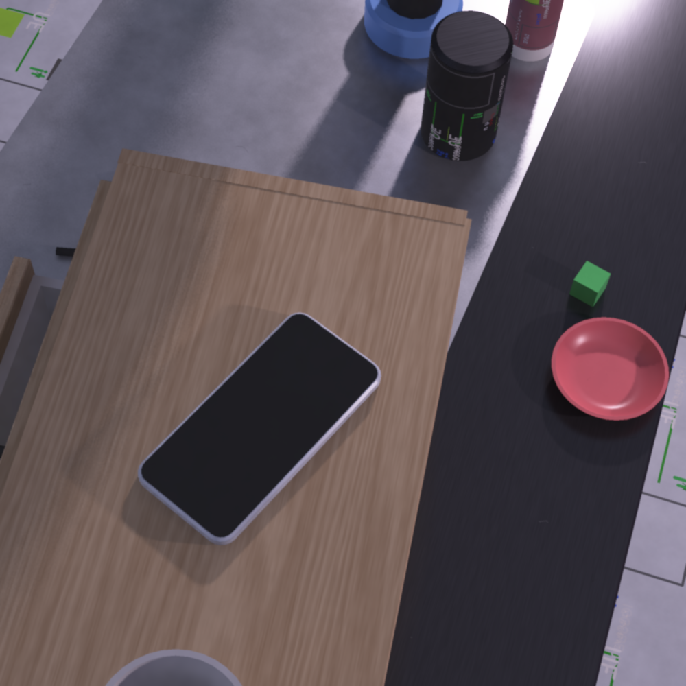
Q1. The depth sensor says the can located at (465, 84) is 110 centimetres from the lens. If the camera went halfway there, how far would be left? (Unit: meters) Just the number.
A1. 0.55

